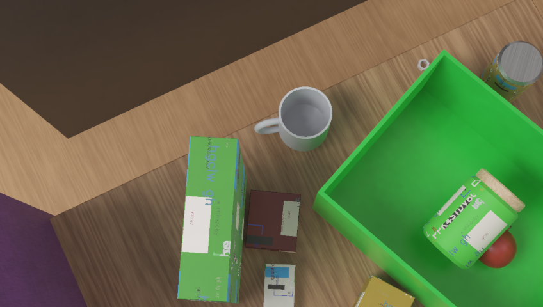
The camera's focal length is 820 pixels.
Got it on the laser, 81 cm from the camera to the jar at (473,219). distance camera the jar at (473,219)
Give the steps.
Distance from the camera ≈ 81.0 cm, as given
Answer: 81.0 cm
